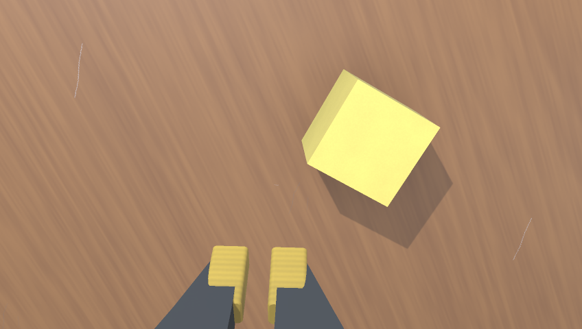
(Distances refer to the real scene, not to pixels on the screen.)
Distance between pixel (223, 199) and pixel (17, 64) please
14 cm

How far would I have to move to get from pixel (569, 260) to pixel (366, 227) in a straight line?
14.1 cm

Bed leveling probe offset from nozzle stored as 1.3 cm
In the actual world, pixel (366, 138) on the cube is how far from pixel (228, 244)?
12.2 cm

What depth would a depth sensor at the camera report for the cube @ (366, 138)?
24.1 cm

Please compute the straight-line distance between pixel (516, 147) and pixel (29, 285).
32.3 cm

